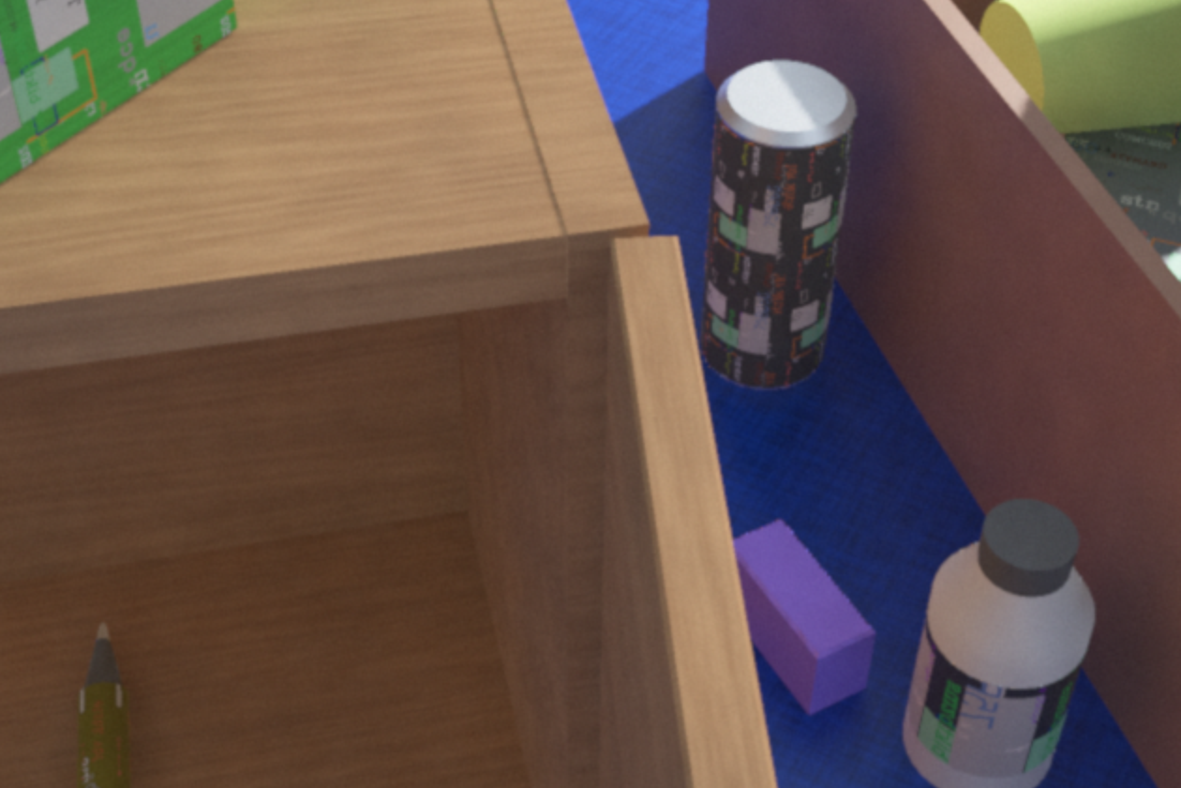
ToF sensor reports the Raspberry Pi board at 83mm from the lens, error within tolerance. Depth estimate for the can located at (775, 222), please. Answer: ~726mm.
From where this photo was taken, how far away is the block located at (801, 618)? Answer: ~665mm.
